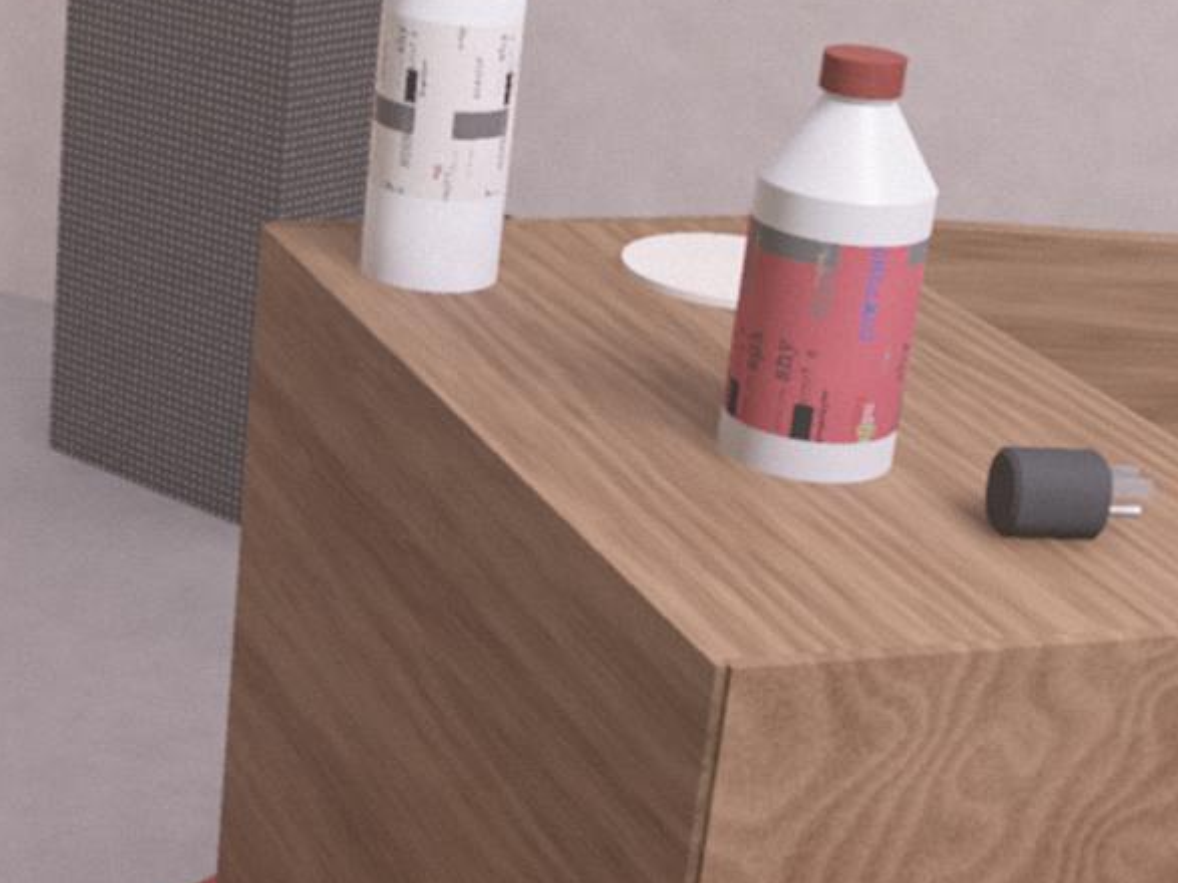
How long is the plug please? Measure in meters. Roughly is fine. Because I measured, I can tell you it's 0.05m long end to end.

0.05m.

